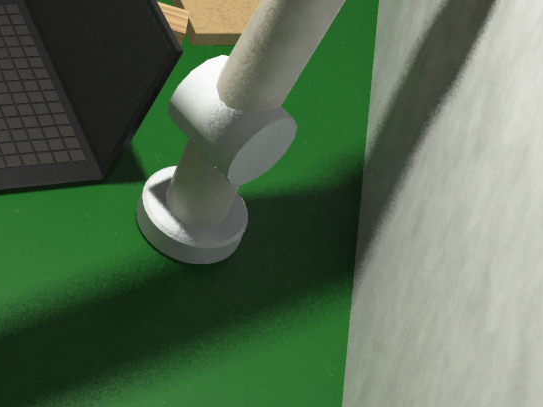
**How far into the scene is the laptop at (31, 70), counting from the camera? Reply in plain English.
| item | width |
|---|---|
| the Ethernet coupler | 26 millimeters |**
The range from the camera to the laptop at (31, 70) is 1646 millimeters.

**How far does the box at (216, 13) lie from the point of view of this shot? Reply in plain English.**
The scene depth at the box at (216, 13) is 1816 millimeters.

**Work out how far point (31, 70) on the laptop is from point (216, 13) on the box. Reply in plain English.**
The vector from point (31, 70) on the laptop to point (216, 13) on the box has a length of 285 millimeters.

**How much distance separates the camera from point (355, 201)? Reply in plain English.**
In camera coordinates, point (355, 201) has a depth of 1692 millimeters.

